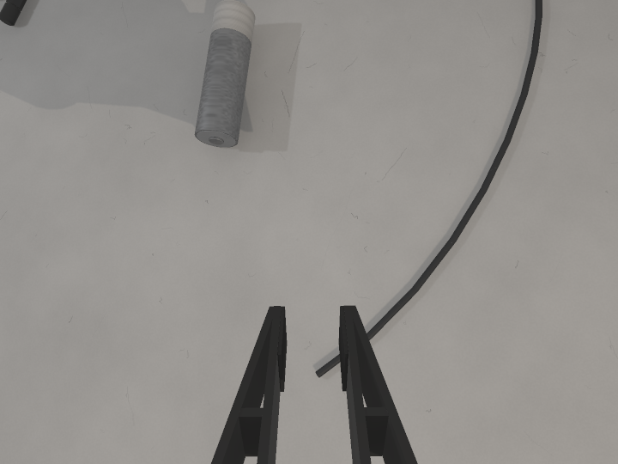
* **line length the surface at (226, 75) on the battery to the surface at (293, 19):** 56 millimeters
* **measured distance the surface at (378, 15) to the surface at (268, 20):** 59 millimeters
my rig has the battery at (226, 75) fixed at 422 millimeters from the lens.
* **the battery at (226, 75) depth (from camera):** 422 millimeters
